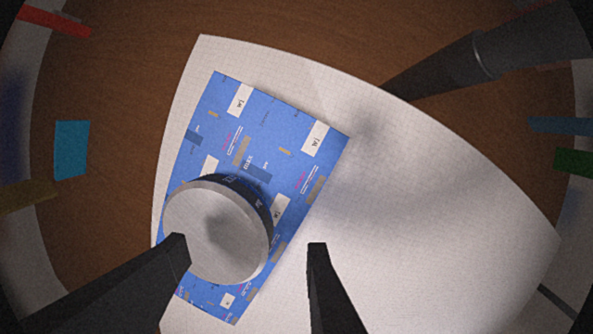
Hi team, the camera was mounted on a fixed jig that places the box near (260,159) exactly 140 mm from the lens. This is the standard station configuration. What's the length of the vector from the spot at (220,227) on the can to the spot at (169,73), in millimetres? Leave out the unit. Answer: 1185
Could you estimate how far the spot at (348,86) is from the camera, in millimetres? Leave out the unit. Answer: 203
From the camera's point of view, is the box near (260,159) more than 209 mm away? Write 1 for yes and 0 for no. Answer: 0
